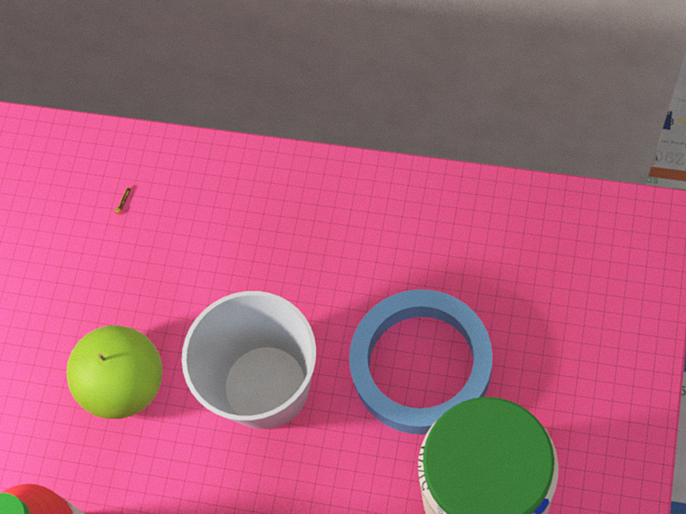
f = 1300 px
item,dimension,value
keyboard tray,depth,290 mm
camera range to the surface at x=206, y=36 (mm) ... 1559
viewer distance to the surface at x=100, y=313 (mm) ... 986
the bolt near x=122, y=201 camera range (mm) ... 1013
